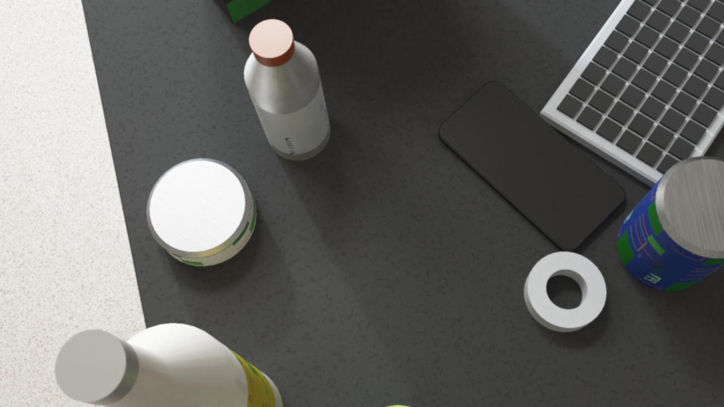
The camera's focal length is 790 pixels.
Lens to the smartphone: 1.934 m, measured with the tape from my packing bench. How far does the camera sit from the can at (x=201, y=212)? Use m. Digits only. 0.629
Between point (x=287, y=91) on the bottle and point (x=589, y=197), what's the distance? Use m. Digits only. 0.264
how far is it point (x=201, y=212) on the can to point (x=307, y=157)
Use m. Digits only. 0.104
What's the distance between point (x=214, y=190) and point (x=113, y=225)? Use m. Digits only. 0.85
